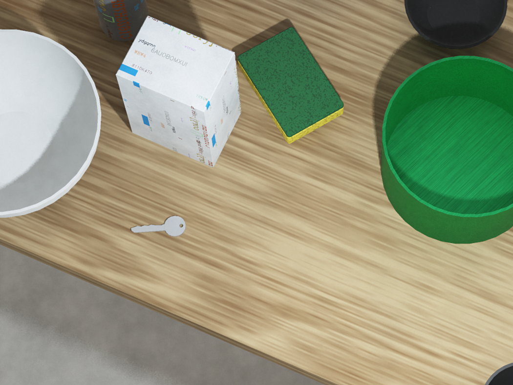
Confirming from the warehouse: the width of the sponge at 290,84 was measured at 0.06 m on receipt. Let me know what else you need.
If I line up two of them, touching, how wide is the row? 0.12 m
